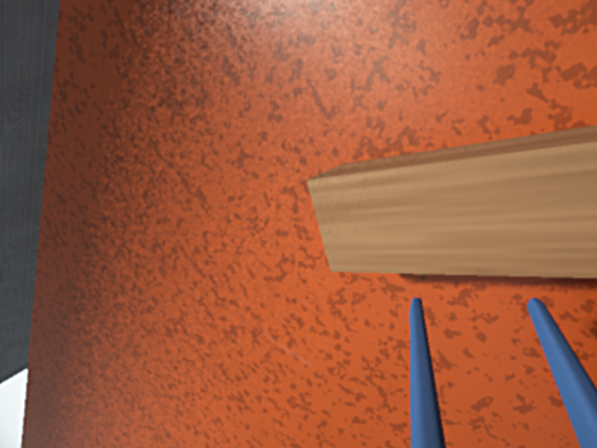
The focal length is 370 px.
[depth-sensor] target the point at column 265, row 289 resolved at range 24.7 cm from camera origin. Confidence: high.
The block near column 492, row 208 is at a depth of 11.4 cm.
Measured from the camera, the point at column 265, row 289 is 24.7 cm away.
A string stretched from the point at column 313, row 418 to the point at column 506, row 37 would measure 25.9 cm.
